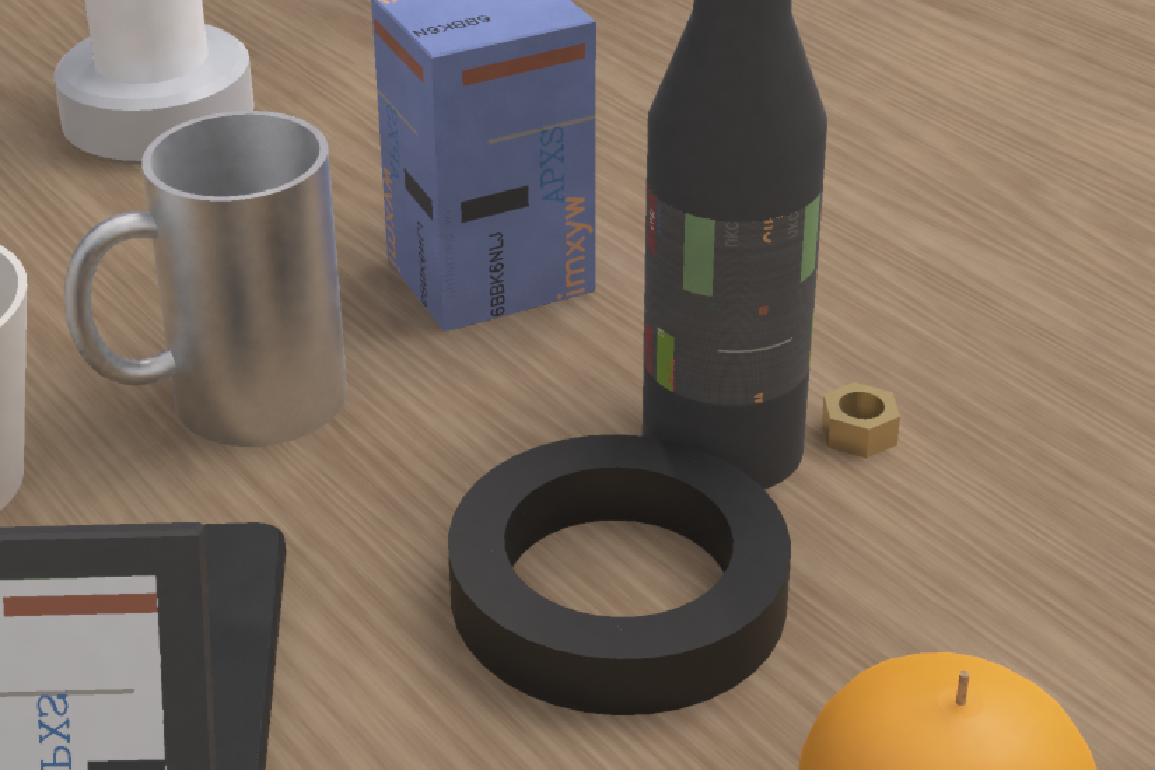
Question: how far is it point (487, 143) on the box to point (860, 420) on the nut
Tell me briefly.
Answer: From point (487, 143) on the box to point (860, 420) on the nut it is 17.7 centimeters.

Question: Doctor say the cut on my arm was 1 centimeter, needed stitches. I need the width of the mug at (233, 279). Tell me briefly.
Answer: The mug at (233, 279) has a width of 10 centimeters.

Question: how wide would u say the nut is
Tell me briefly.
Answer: The physical width of the nut comes out to 2.8 centimeters.

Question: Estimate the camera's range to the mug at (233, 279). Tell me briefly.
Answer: The distance from the camera to the mug at (233, 279) is 69.2 centimeters.

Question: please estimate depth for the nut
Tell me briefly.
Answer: The nut is at a depth of 70.7 centimeters.

